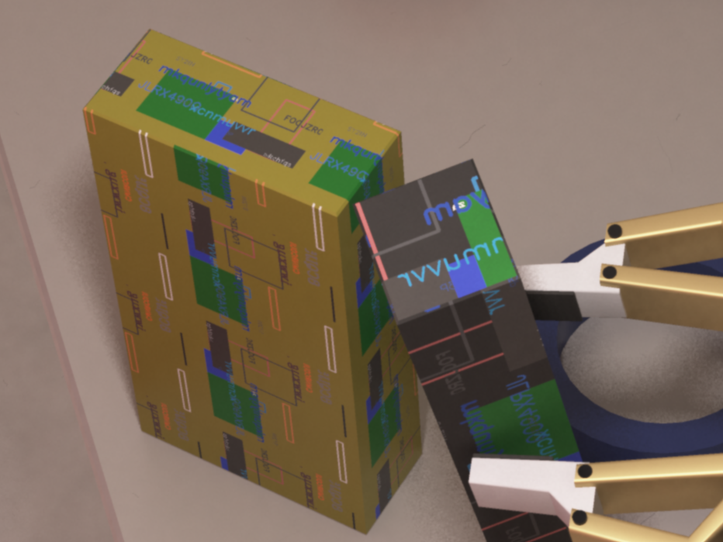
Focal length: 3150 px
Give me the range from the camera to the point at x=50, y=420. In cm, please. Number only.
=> 221.2
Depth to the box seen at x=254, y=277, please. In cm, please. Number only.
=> 103.7
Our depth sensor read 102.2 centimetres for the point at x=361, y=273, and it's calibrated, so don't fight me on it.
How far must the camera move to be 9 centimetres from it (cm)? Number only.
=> 93.2
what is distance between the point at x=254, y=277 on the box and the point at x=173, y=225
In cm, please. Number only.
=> 3.2
